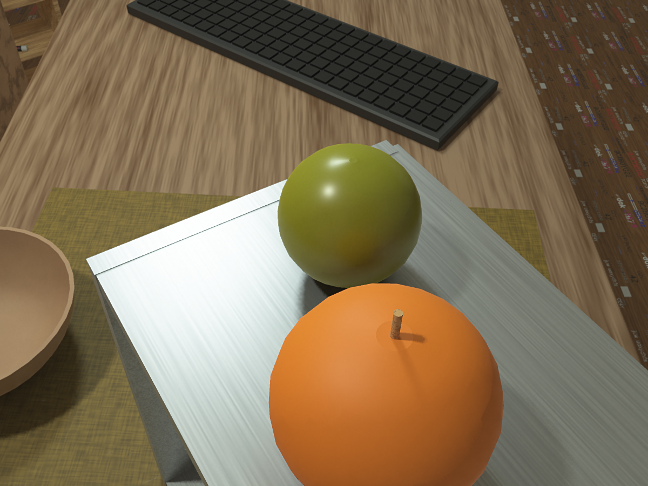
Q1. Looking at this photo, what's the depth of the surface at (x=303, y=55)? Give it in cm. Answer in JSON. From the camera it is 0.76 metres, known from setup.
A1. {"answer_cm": 76}

